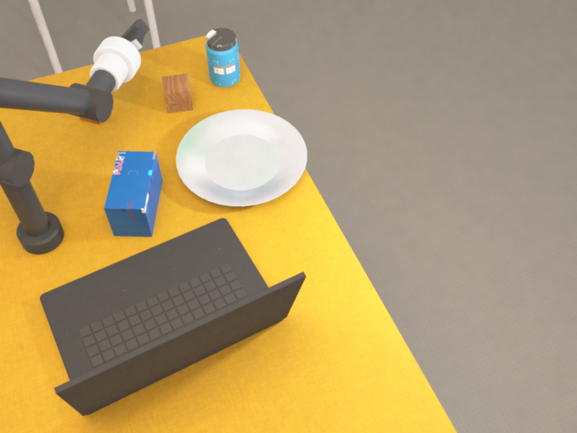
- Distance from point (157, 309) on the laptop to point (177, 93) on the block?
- 47.5 cm
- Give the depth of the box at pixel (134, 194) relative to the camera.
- 114.6 cm
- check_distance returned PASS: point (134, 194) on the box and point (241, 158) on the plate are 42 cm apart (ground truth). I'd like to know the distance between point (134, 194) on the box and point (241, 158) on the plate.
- 42 cm
